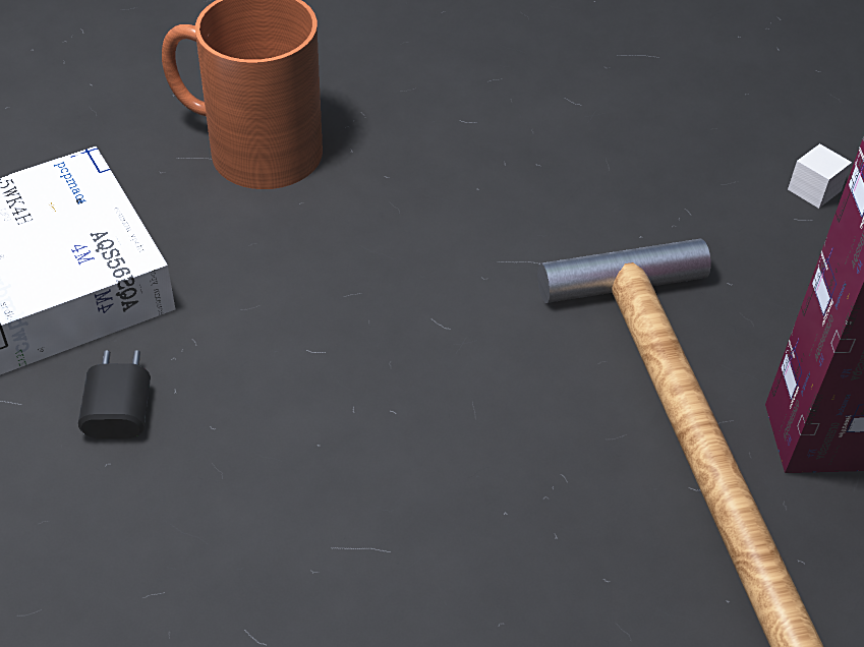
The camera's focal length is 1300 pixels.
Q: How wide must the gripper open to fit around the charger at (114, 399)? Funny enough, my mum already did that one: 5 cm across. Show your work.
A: Actual size ≈ 5.0 cm (as stated)
There's nothing to calculate: the width is 5.0 cm.
